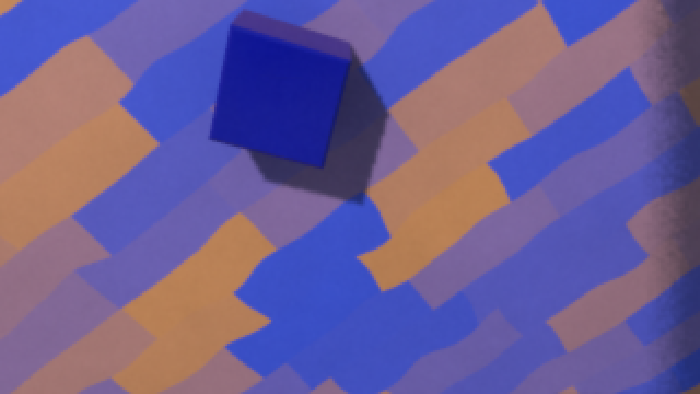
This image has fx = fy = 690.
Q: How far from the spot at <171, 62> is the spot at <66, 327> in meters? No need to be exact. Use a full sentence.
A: The segment joining the spot at <66, 327> and the spot at <171, 62> has a length of 0.14 m.
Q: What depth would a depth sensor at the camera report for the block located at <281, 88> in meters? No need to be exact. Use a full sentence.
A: Seen from the camera, the block located at <281, 88> lies at a depth of 0.27 m.
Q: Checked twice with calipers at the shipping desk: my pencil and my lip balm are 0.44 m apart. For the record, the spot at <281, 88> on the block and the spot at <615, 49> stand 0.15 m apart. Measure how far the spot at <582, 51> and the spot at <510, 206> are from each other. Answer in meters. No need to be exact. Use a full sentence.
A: From the spot at <582, 51> to the spot at <510, 206> it is 0.08 m.
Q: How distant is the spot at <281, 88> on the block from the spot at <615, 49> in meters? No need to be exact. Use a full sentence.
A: In the real scene, the spot at <281, 88> on the block and the spot at <615, 49> are separated by 0.15 m, point to point.
